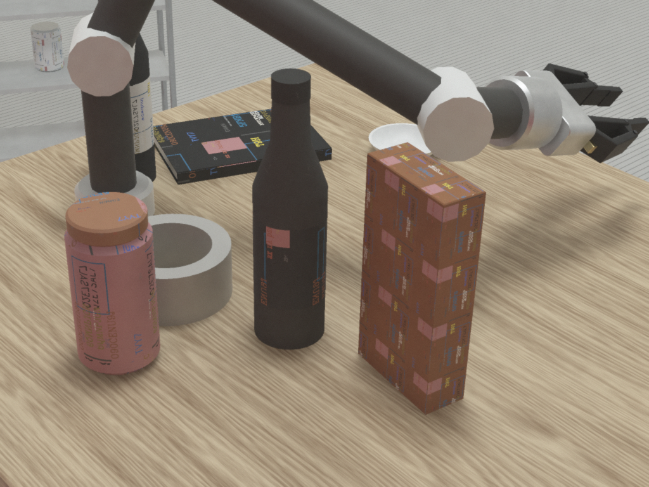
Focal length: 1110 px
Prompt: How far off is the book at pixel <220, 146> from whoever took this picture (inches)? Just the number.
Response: 47.7

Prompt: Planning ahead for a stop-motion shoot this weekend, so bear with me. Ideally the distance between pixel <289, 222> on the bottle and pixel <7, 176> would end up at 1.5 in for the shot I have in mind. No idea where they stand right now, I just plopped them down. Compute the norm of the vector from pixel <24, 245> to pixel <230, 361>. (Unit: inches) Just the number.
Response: 10.7

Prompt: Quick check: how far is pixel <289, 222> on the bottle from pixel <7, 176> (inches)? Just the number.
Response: 17.4

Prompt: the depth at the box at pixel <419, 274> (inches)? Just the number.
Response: 31.8

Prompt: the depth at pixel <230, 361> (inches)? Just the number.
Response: 35.7

